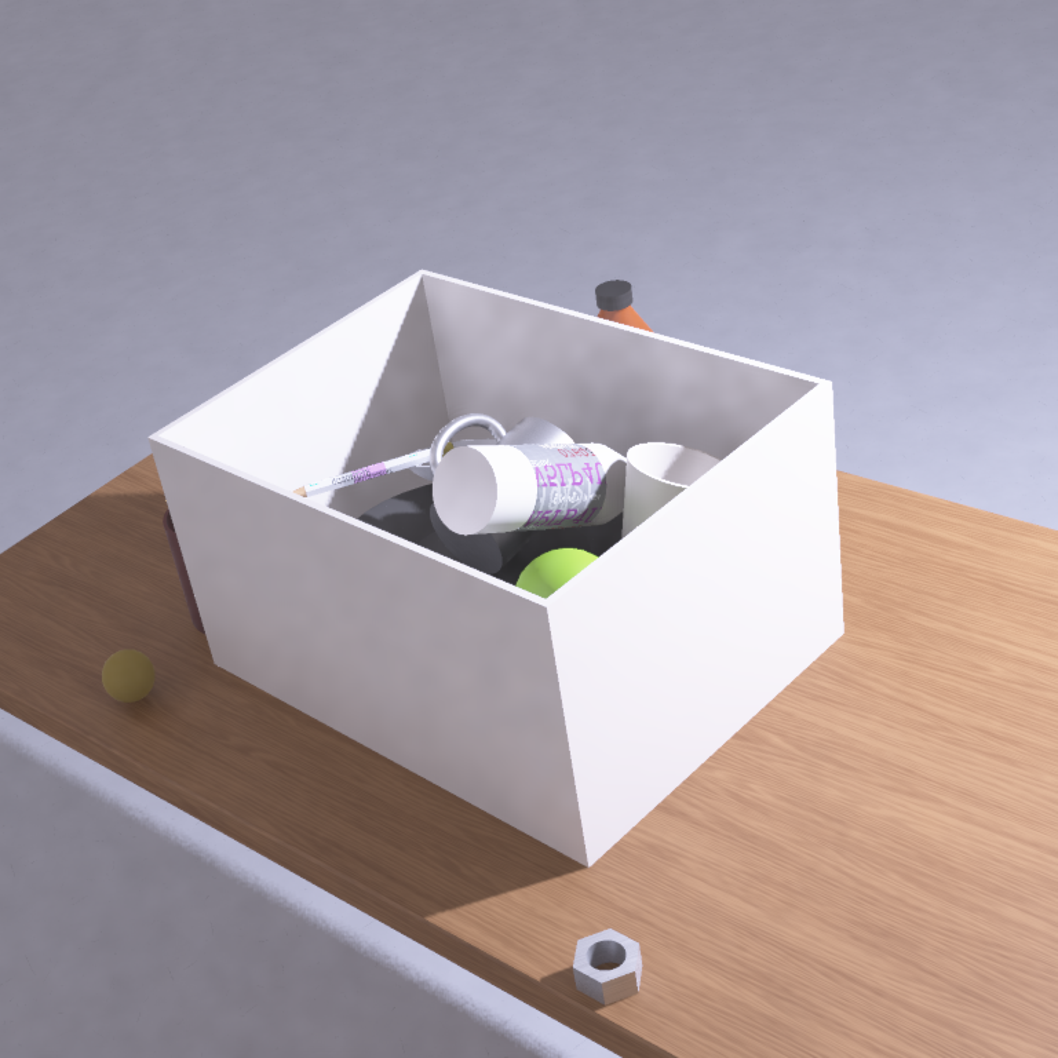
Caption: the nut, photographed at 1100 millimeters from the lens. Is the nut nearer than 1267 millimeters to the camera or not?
yep
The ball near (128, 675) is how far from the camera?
1432 millimeters
